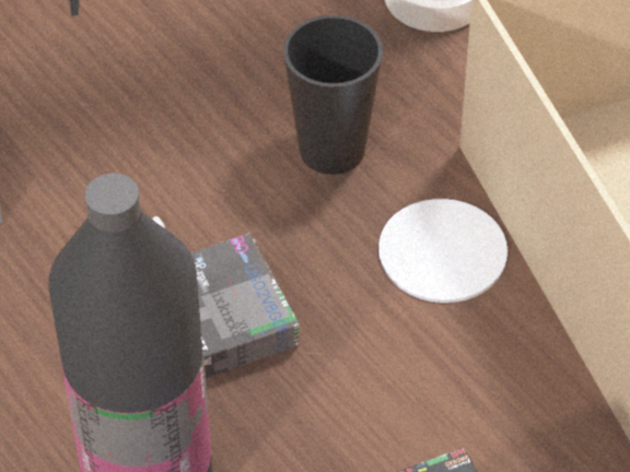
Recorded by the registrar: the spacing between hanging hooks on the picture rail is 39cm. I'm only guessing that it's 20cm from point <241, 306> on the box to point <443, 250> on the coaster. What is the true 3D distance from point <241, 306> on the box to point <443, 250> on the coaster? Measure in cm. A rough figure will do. It's about 17cm.
